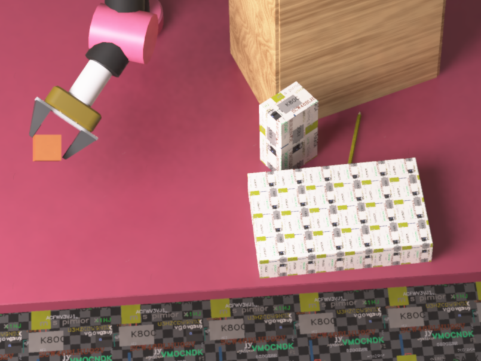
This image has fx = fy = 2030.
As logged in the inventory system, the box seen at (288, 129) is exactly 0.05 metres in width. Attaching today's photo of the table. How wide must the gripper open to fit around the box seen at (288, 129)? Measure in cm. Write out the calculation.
True size ≈ 5.0 cm (from the question)
So the width is 5.0 cm.
